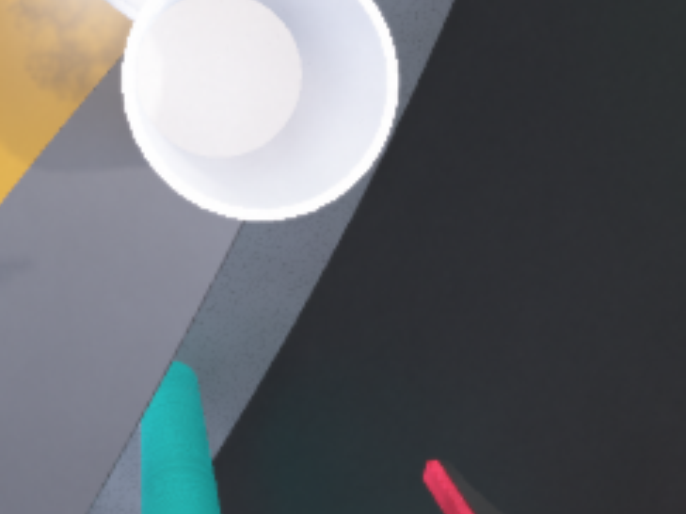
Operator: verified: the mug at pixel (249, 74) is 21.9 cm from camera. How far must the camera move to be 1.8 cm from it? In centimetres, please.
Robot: It works out to 20.1 cm.
